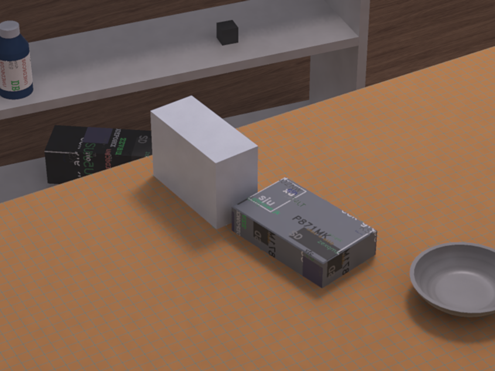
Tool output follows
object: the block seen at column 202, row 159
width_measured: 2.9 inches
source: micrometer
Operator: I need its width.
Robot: 2.9 inches
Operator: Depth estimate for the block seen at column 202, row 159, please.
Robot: 30.3 inches
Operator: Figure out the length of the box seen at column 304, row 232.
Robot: 2.8 inches
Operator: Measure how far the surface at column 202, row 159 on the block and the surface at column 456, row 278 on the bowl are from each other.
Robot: 5.9 inches
